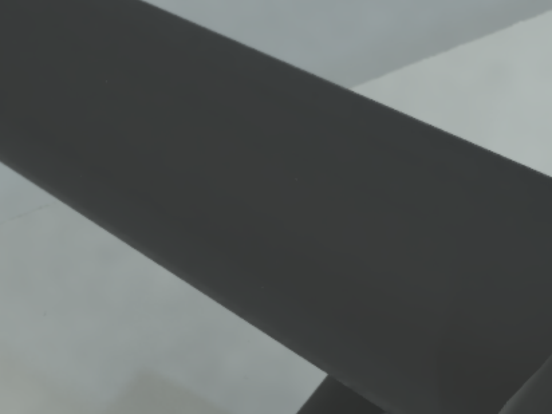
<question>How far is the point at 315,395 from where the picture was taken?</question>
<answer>47.2 centimetres</answer>
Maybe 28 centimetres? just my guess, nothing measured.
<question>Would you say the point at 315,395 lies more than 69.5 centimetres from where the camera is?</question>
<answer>No</answer>
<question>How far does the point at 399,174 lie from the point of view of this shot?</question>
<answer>31 centimetres</answer>
